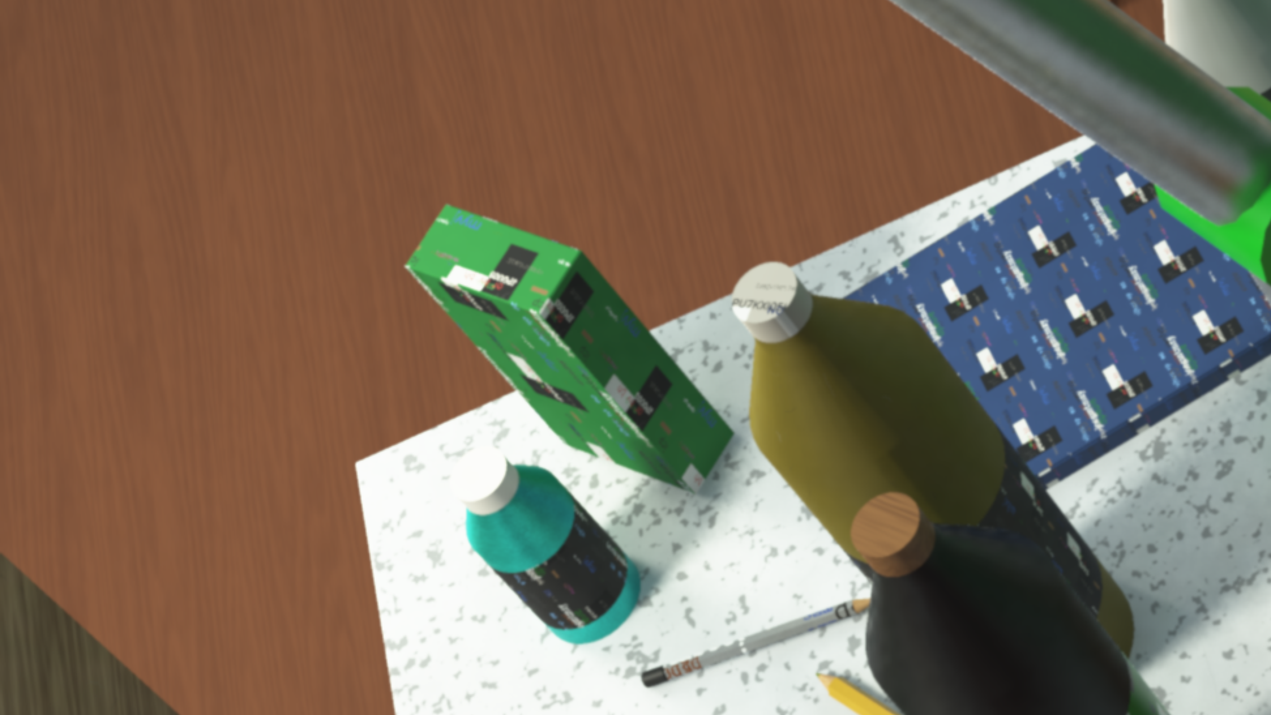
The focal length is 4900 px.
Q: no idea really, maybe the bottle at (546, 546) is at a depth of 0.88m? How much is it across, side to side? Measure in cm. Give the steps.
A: Distance ≈ 235.4 cm
Edges: (502, 578), (580, 505)
Apparent size = √((580 - 502)² + (578 - 505)²) = 107 px
Real size = distance · apparent size / focal length = 235.4 · 107 / 4900 = 5.1 cm
